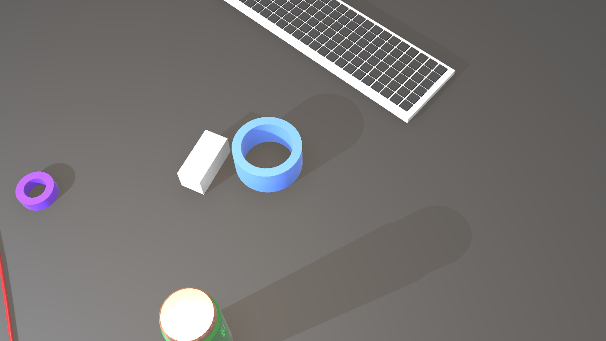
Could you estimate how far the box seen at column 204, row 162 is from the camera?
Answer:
Around 85.1 centimeters
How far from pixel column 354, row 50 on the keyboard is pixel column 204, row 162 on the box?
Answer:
Around 32.4 centimeters
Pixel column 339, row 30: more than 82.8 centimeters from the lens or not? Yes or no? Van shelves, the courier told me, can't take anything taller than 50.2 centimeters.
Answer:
Yes
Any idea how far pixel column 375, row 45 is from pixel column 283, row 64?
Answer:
Around 15.9 centimeters
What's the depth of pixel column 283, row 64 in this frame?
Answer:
Around 98.9 centimeters
